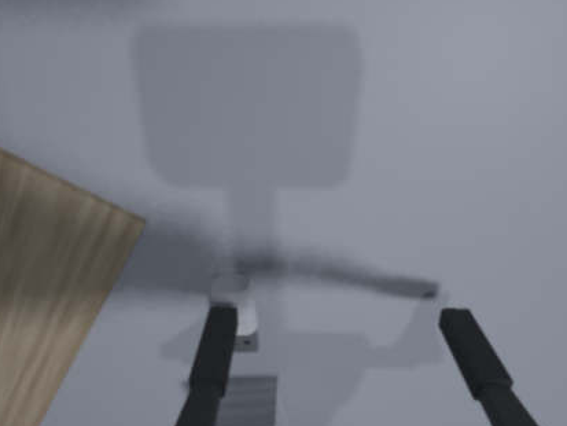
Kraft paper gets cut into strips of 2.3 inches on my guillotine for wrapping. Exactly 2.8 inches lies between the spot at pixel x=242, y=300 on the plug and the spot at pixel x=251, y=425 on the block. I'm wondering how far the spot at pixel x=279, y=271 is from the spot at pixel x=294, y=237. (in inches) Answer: 0.8 inches.
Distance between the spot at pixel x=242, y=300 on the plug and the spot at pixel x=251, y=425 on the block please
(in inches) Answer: 2.8 inches.
